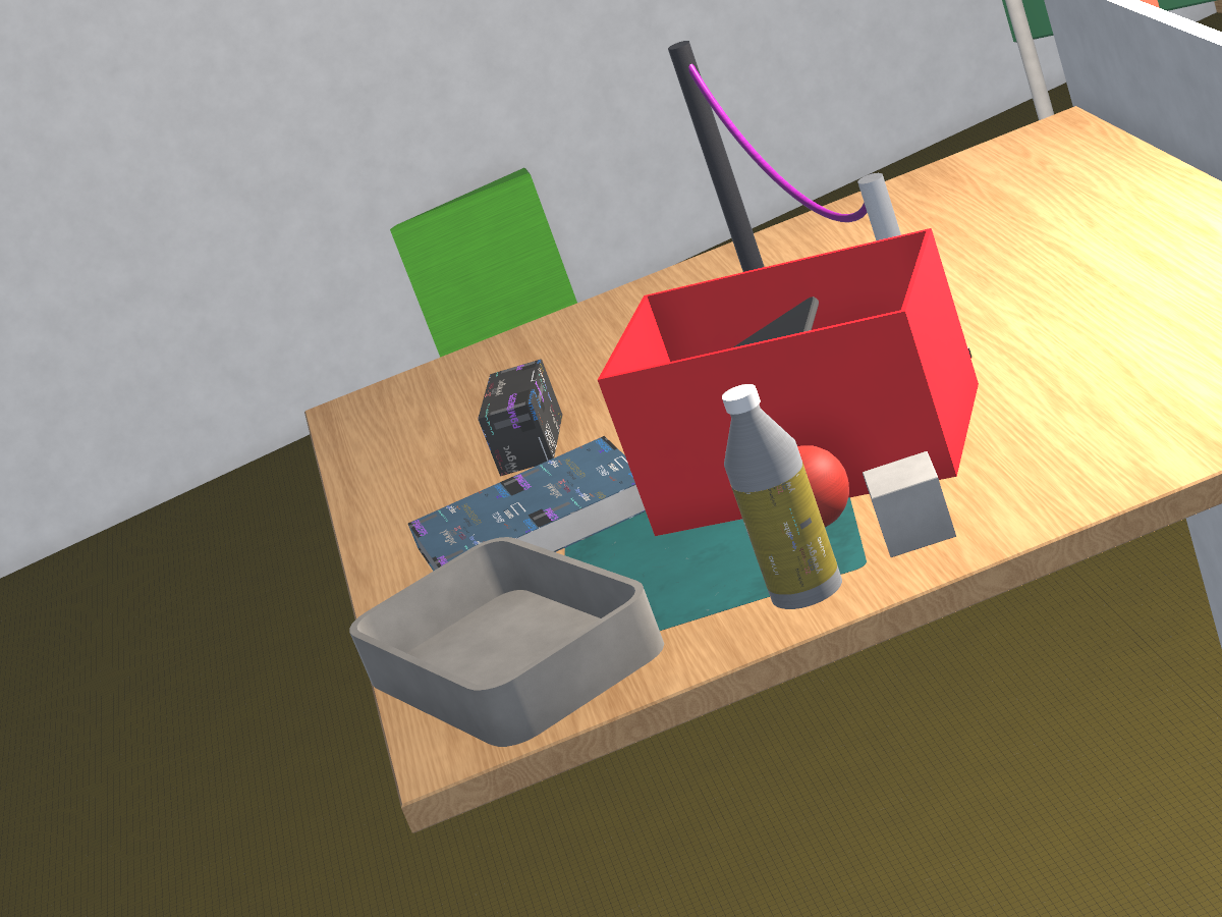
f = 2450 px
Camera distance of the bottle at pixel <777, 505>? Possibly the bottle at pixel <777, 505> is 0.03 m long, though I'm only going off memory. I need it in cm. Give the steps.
Actual size ≈ 20.3 cm
Edge pixels: (737, 386), (811, 604)
Size in the image = √((811 − 737)² + (604 − 386)²) = 230 px
Distance from the camera = focal length × actual size / size in the image = 2450 × 20.3 / 230 = 216.2 cm
